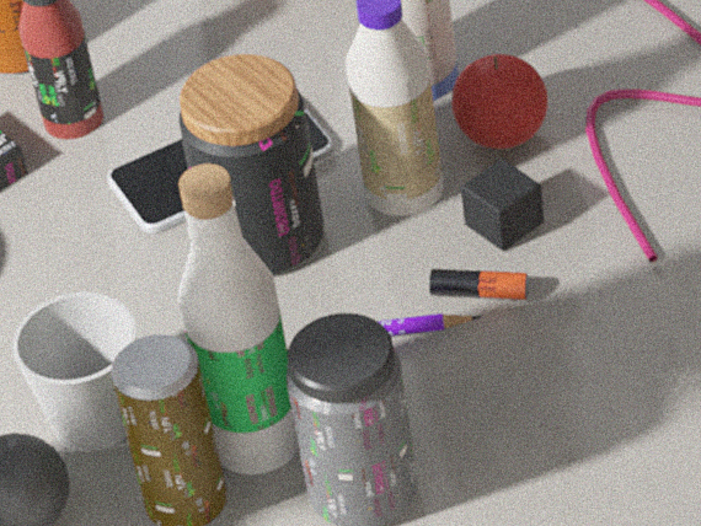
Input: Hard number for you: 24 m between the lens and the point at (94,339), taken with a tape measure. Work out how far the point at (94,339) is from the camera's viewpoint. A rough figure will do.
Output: I think there's been a mix-up: it looks like 1.8 m, not 24 m.
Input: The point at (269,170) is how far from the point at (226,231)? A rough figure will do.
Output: 0.2 m
